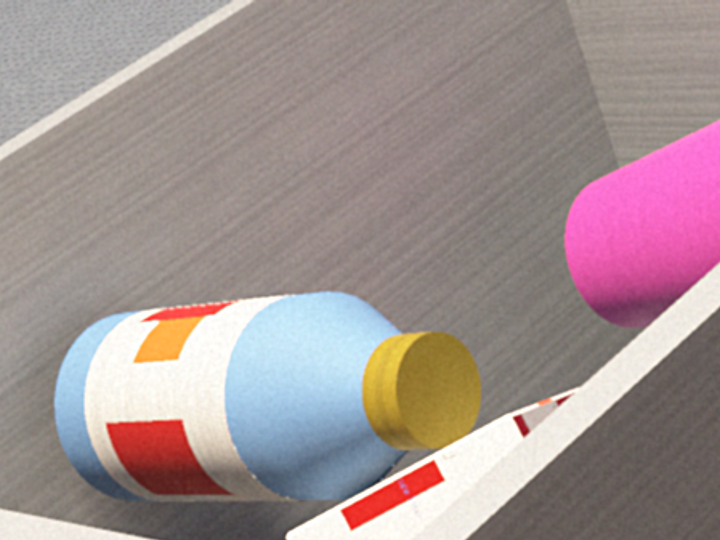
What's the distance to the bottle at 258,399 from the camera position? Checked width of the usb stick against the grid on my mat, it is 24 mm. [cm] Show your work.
Real size ≈ 5.3 cm
Endpoints: (265, 298), (269, 498)
Size in pixels = √((269 − 265)² + (498 − 298)²) = 200 px
Focal length ≈ 2270 px
Distance from the camera = focal length × real size / size in pixels = 2270 × 5.3 / 200 = 60.2 cm
